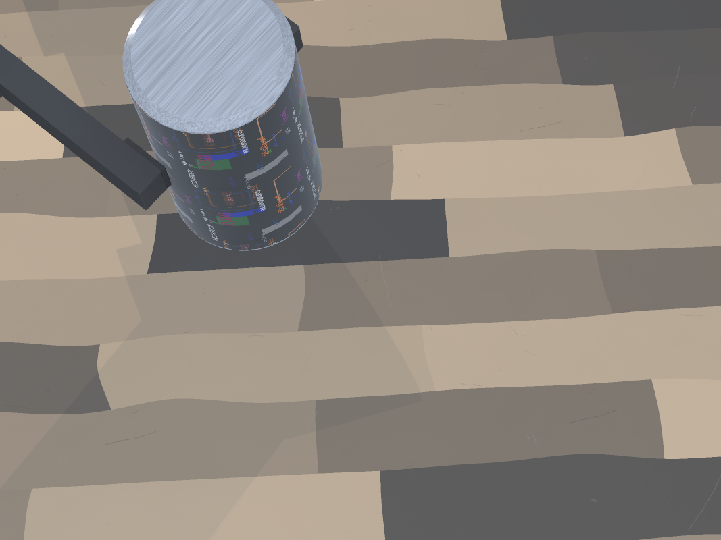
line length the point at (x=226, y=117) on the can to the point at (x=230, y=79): 1.6 cm
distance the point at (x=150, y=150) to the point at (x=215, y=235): 26.4 cm
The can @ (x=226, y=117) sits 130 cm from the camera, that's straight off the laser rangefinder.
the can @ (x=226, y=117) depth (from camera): 130 cm
